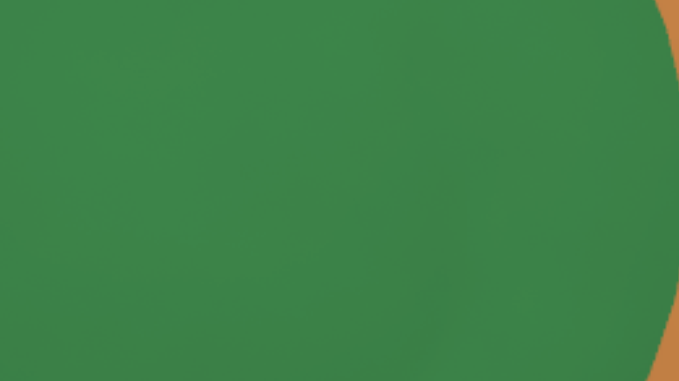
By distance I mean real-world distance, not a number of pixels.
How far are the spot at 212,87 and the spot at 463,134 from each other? approx. 2.4 inches
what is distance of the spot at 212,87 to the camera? approx. 7.4 inches
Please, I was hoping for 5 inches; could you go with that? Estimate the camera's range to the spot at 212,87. approx. 7.4 inches
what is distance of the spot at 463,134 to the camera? approx. 7.9 inches
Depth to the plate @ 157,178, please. approx. 7.5 inches
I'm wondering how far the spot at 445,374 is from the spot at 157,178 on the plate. approx. 3.5 inches
